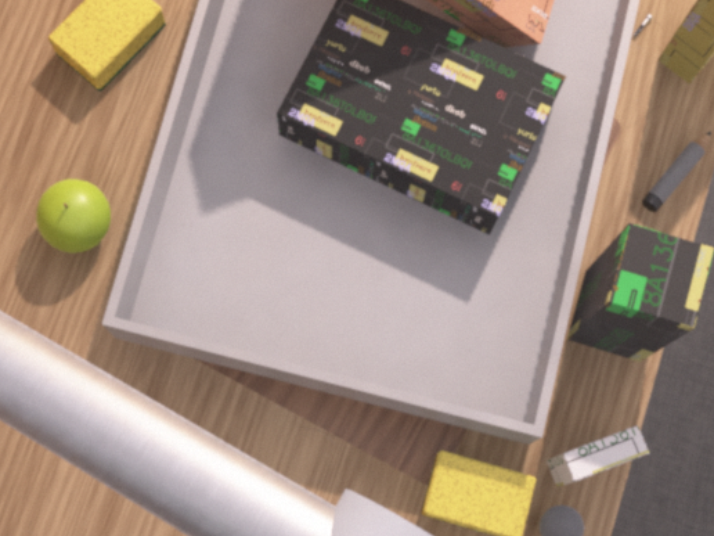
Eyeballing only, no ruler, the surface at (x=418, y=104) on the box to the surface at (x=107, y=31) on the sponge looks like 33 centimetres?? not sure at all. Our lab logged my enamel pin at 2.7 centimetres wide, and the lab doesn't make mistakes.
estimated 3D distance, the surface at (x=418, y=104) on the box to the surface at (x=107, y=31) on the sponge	30.9 centimetres.
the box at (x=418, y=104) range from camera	120 centimetres.
